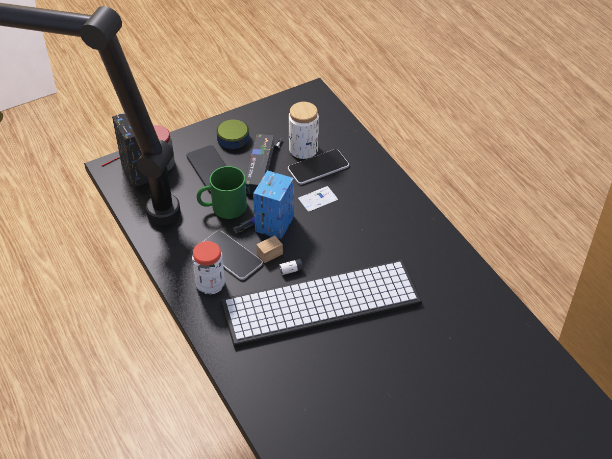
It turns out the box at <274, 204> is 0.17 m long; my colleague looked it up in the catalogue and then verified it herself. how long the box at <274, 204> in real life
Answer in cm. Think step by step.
True size ≈ 17.0 cm (as stated)
Answer: 17.0 cm
